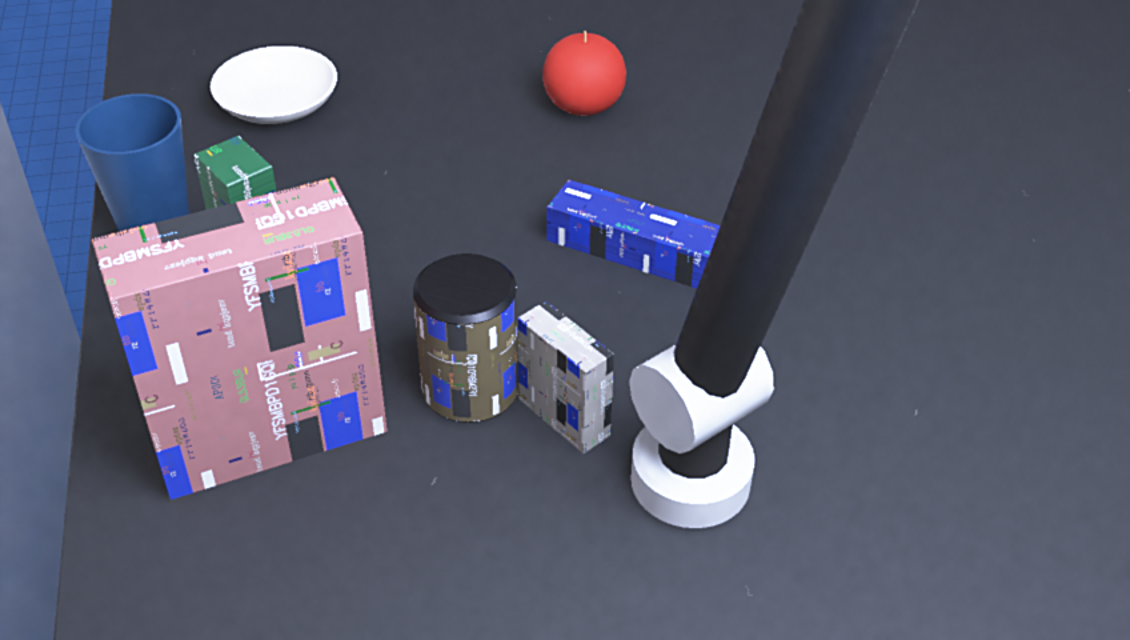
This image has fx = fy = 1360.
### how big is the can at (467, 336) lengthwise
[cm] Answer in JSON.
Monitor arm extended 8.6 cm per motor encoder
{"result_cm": 12.5}

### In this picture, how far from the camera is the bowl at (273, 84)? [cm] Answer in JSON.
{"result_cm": 133.1}

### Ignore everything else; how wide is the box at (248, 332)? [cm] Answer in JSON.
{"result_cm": 16}

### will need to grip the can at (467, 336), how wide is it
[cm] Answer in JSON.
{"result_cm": 7.1}

